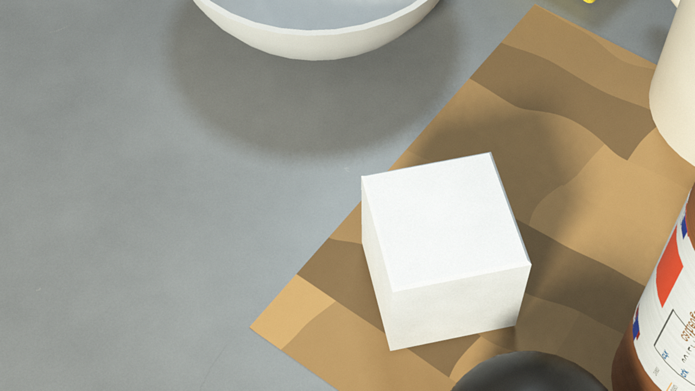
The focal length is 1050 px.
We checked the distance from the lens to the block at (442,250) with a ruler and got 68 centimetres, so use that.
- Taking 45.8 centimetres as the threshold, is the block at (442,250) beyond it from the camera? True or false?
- true
